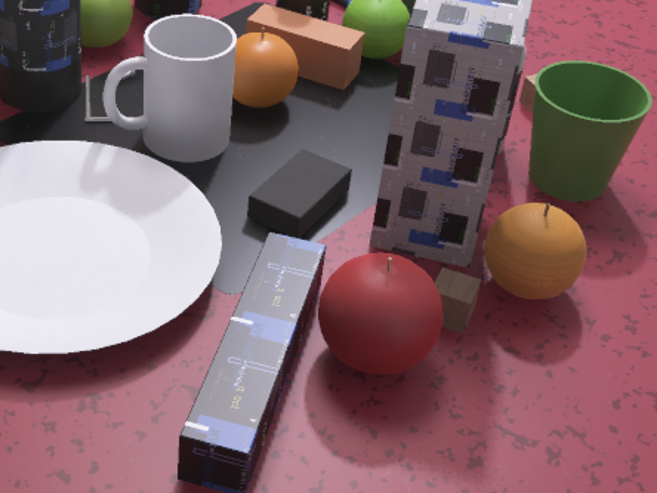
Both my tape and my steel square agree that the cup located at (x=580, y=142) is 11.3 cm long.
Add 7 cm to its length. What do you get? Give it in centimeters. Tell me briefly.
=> It works out to 18.3 cm.
